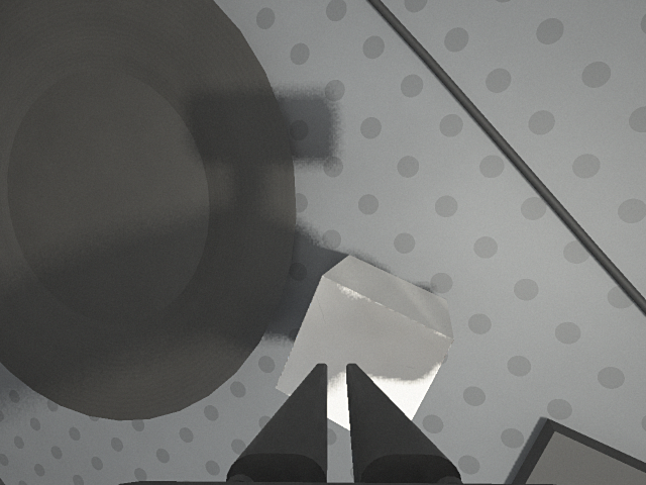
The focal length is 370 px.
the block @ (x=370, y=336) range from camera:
5 inches
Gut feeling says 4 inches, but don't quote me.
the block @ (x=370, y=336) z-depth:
5 inches
